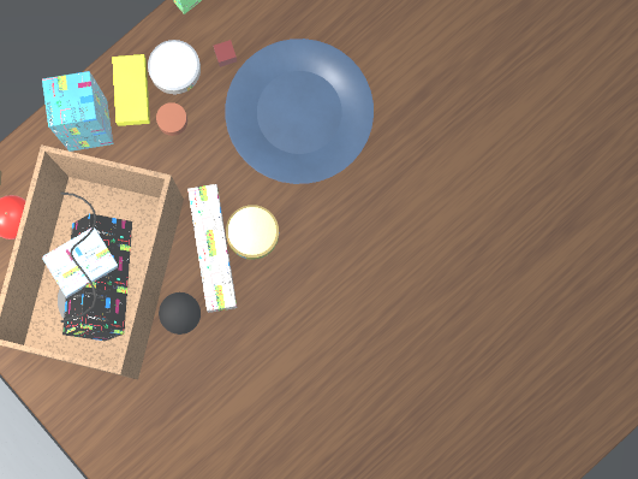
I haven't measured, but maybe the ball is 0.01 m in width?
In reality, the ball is 0.06 m wide.
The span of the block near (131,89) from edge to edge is 0.05 m.
